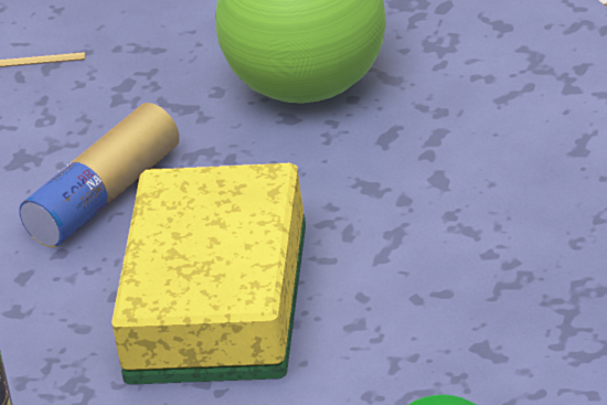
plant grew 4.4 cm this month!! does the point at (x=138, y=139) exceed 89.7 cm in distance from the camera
Yes

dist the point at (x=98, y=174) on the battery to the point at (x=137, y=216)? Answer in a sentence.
The vector from the point at (x=98, y=174) on the battery to the point at (x=137, y=216) has a length of 4.8 cm.

